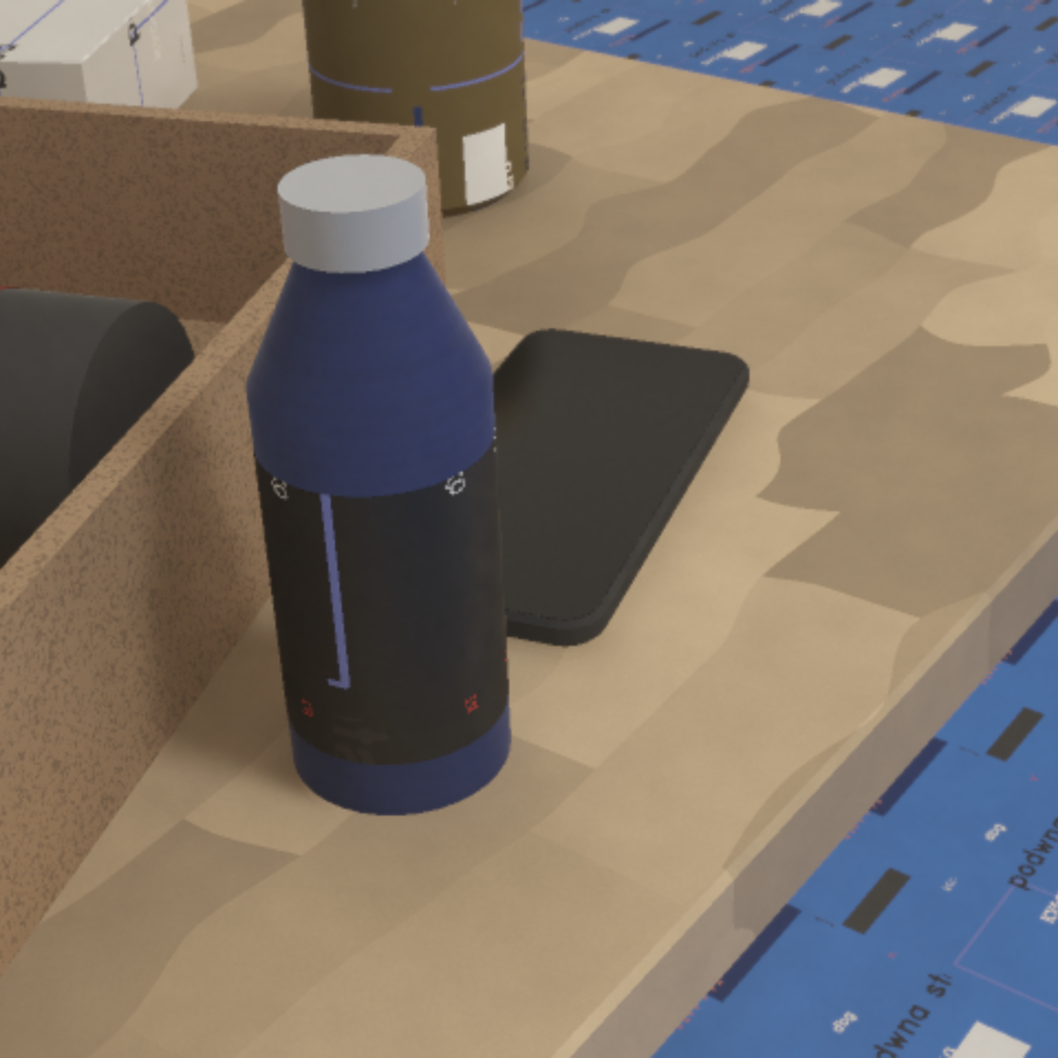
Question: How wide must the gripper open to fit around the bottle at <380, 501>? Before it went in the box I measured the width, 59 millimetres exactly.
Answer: 59 millimetres

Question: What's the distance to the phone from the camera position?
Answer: around 657 millimetres

